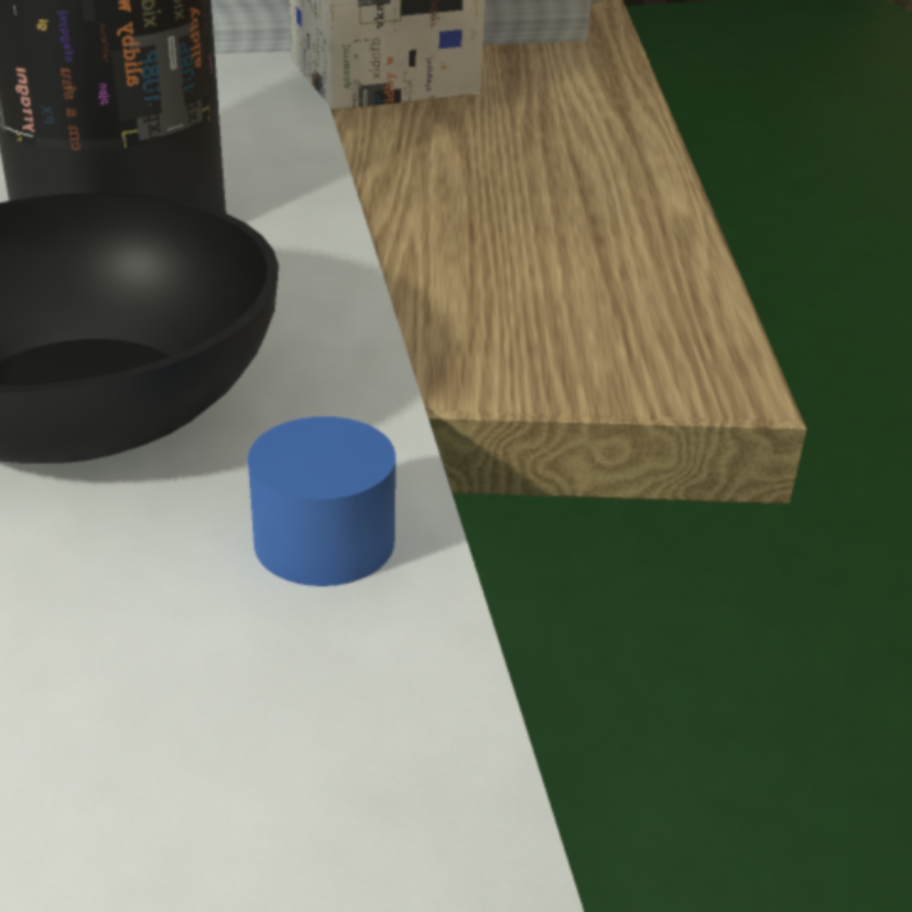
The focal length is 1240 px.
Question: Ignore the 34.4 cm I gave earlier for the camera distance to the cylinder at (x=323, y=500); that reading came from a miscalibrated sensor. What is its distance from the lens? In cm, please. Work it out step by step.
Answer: Actual span ~ 3.1 cm
Opposite edges: (251, 501), (394, 501)
Span in pixels = 394 - 251 = 143 px
Depth = focal length * actual span / span in pixels = 1240 * 3.1 / 143 = 26.9 cm
